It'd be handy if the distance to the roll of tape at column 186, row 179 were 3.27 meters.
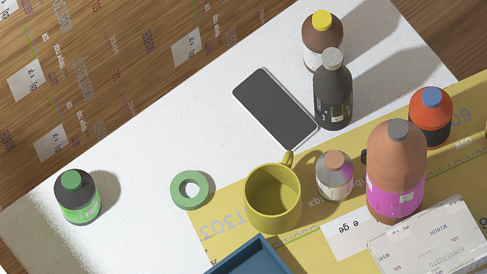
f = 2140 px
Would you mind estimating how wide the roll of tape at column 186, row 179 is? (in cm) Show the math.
Distance ~ 329.5 cm
Edges: (170, 195), (208, 185)
Apparent size = sqrt((208 - 170)**2 + (195 - 185)**2) = 39 px
True size = distance * apparent size / focal length = 329.5 * 39 / 2140 = 6.0 cm
